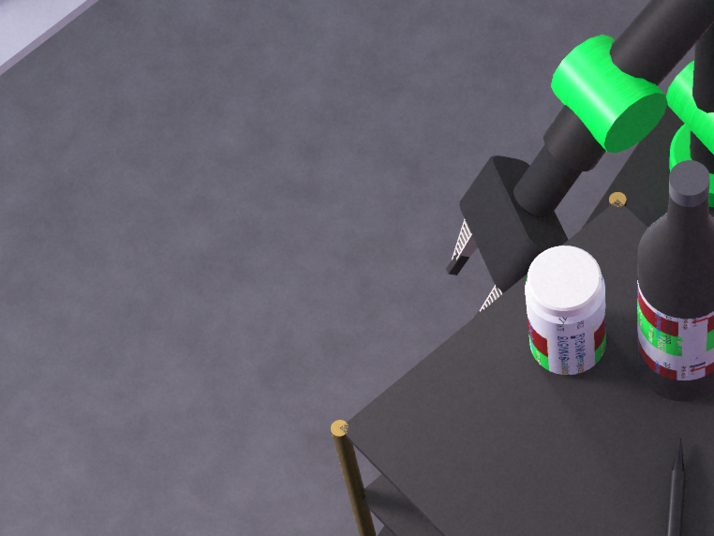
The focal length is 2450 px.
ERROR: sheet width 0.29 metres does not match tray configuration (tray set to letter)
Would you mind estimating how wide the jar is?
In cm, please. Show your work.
Distance from the camera ≈ 197.5 cm
Edge pixels: (526, 311), (604, 308)
Size in the image = √((604 − 526)² + (311 − 308)²) = 78 px
Real size = distance from the camera × size in the image / focal length = 197.5 × 78 / 2450 = 6.3 cm
